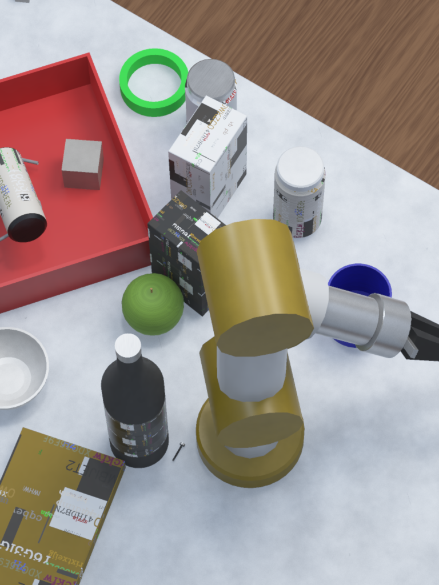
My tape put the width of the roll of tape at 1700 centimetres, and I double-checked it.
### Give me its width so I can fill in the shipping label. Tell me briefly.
It looks closer to 9 centimetres, so I'd double-check that 1700 centimetres.

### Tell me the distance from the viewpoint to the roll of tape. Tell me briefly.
It's about 278 centimetres away.

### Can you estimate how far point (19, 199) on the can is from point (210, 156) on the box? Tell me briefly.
About 26 centimetres, straight-line.

